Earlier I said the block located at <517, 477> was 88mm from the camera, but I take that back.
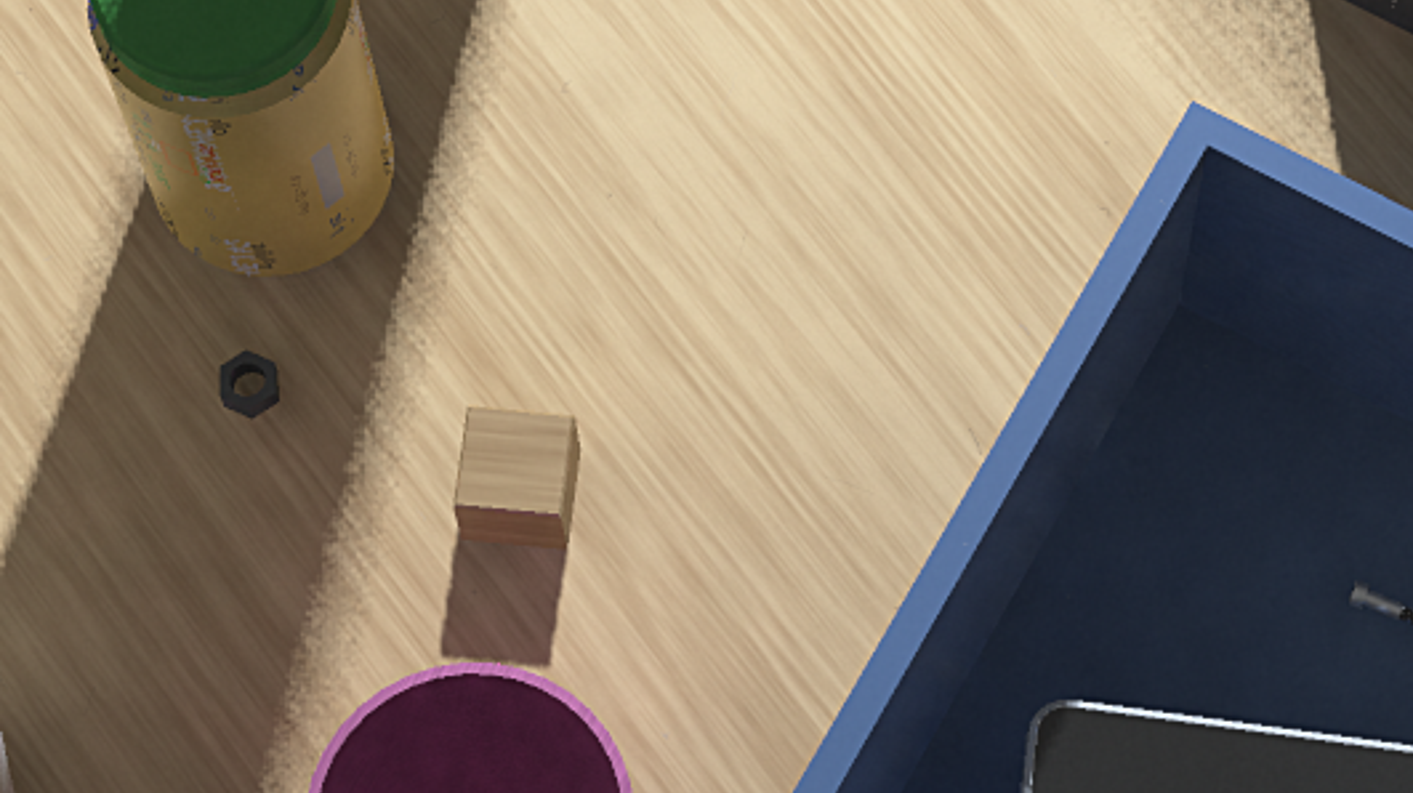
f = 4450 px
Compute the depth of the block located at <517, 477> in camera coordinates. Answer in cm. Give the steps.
True size ≈ 3.4 cm
Endpoints: (457, 470), (576, 485)
Size in pixels = √((576 - 457)² + (485 - 470)²) = 120 px
Depth = focal length · true size / size in pixels = 4450 · 3.4 / 120 = 126.1 cm
